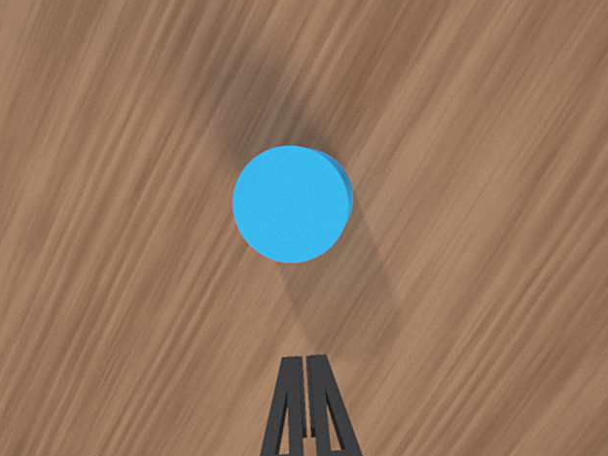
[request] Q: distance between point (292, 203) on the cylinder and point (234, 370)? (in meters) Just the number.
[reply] 0.098
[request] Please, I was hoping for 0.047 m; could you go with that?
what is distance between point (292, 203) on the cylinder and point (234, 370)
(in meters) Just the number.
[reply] 0.098
